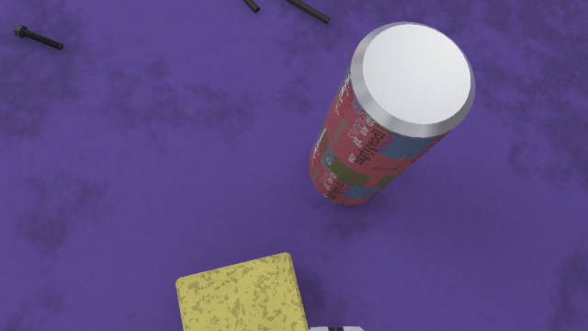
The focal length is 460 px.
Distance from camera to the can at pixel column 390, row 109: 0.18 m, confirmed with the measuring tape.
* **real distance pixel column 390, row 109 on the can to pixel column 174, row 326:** 0.18 m
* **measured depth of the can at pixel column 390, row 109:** 0.18 m
